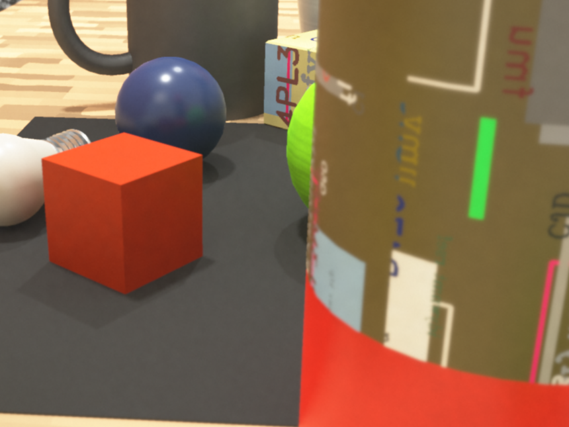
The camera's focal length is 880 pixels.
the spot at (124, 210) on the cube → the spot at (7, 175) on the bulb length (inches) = 2.2
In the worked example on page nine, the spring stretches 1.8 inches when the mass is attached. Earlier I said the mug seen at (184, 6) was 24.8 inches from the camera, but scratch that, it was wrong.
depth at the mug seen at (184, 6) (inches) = 15.1
